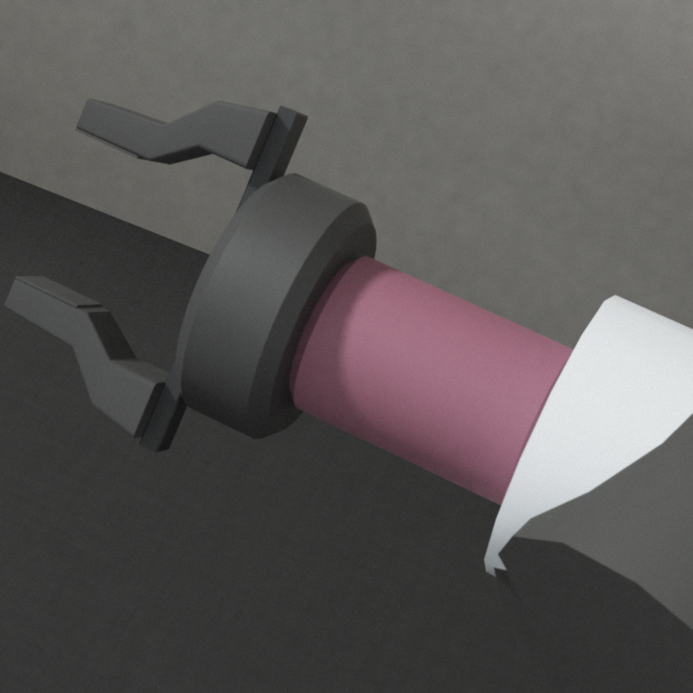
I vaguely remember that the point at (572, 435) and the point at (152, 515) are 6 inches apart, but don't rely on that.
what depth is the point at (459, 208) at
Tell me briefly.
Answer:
That's 27 inches.
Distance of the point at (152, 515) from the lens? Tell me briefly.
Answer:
The point at (152, 515) sits about 29 inches away.
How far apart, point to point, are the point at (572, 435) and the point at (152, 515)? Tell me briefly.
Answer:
About 11 inches apart.
